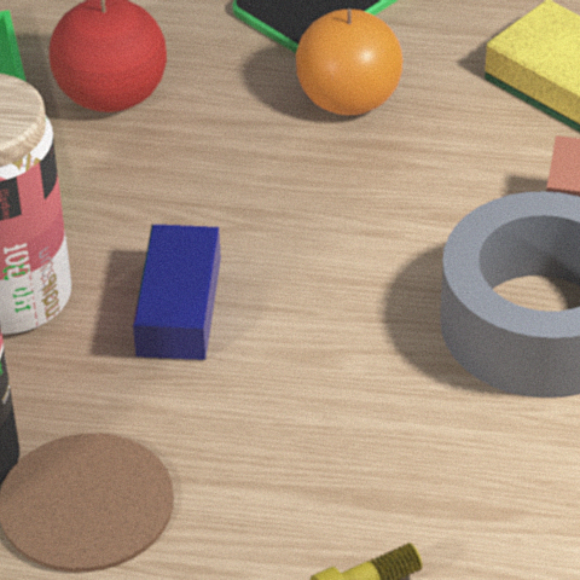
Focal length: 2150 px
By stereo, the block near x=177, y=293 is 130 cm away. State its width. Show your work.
Distance from the camera ≈ 130.0 cm (given)
Edge pixels: (141, 286), (214, 297)
Size in pixels = √((214 - 141)² + (297 - 286)²) = 74 px
Actual size = distance from the camera · size in pixels / focal length = 130.0 · 74 / 2150 = 4.5 cm
